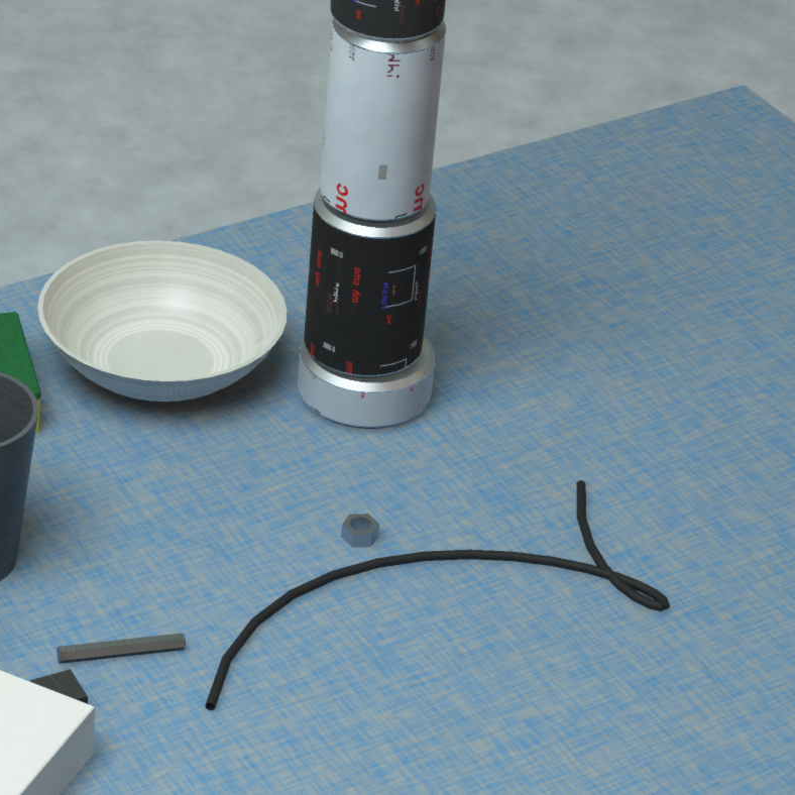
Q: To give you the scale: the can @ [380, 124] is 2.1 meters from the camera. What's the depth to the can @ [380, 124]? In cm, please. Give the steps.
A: Distance ≈ 210.0 cm (as stated)
So the depth is 210.0 cm.
